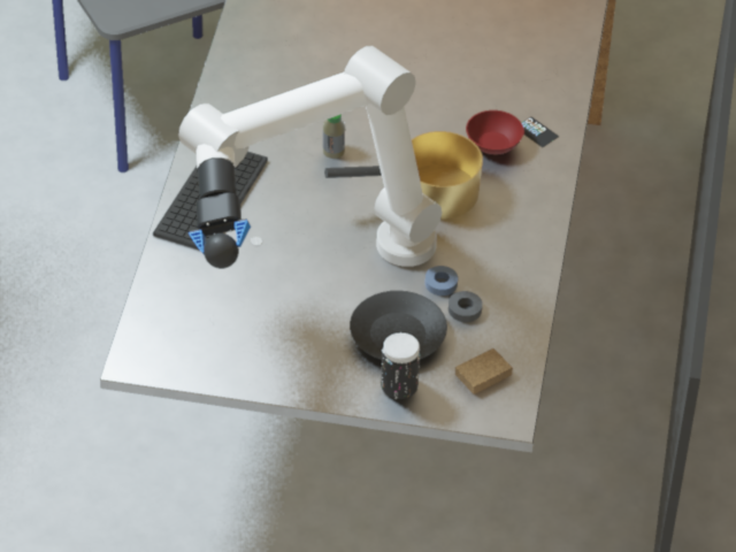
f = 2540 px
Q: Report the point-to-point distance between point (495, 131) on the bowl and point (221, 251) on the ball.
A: 0.98 m
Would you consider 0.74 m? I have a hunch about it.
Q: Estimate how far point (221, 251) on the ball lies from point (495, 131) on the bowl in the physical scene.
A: 0.98 m
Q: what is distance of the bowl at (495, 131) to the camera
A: 5.47 m
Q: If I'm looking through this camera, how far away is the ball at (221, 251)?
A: 4.71 m
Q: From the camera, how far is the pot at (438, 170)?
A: 5.39 m
